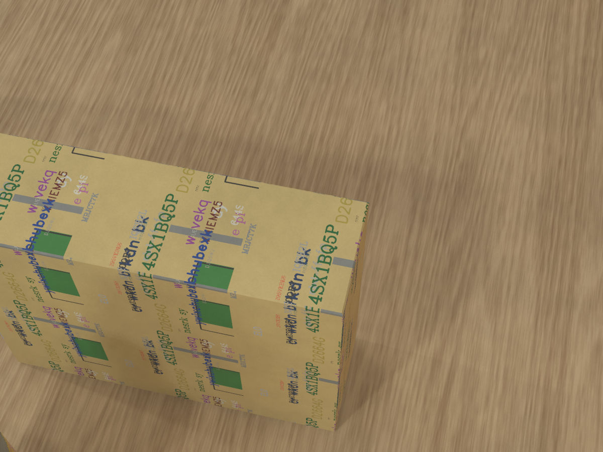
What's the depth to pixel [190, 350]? 50.4 centimeters
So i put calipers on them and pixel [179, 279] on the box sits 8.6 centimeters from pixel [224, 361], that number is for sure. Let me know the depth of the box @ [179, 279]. 43.7 centimeters
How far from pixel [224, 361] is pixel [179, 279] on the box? 8.6 centimeters
